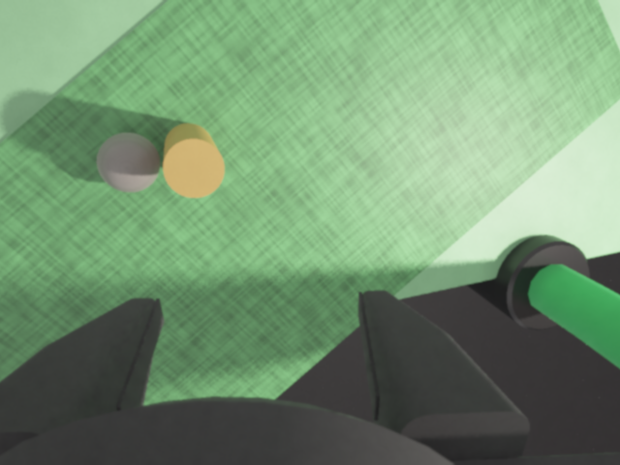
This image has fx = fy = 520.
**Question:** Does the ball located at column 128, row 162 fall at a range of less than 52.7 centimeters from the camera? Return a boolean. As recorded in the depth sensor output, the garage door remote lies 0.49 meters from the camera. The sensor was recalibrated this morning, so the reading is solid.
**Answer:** True.

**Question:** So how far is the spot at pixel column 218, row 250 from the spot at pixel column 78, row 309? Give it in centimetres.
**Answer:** It comes to 11.1 centimeters.

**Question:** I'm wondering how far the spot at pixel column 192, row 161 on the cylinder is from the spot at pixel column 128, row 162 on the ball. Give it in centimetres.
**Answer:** The distance is about 6 centimeters.

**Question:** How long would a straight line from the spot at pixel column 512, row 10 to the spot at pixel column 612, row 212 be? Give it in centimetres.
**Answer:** About 22.4 centimeters, straight-line.

